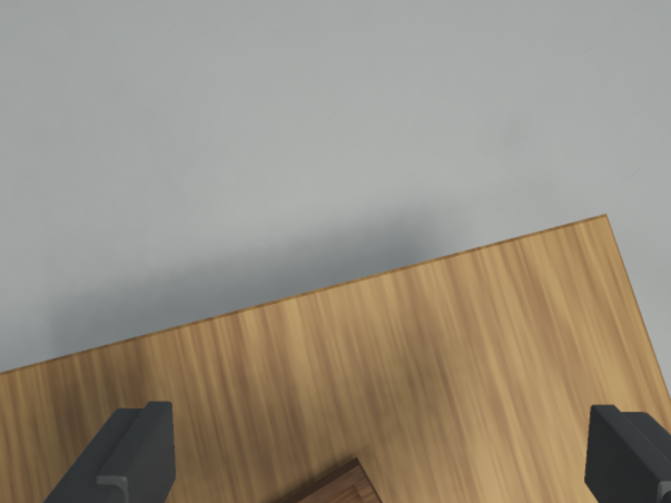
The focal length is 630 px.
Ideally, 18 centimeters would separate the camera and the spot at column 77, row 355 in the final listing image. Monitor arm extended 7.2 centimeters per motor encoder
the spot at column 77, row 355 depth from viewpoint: 33.1 centimeters
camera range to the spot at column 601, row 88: 107.1 centimeters
